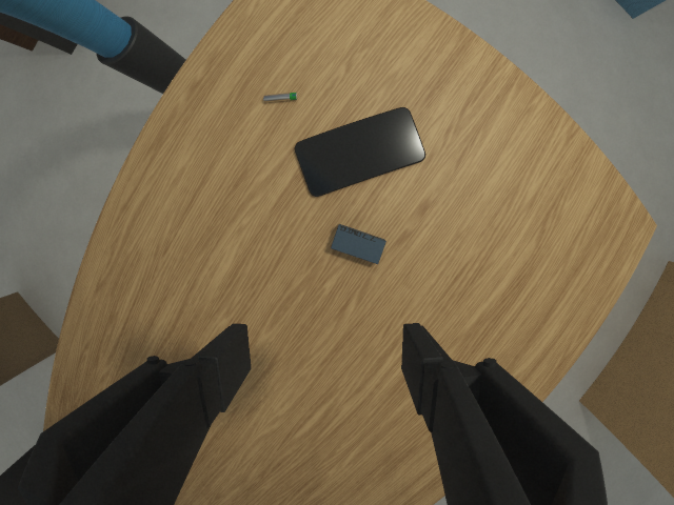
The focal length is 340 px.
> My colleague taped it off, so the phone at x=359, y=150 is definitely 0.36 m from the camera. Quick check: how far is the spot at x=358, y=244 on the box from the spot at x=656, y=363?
I get 1.248 m.
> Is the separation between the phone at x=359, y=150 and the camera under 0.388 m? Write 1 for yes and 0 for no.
1
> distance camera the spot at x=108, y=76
The camera is 0.899 m from the spot at x=108, y=76.
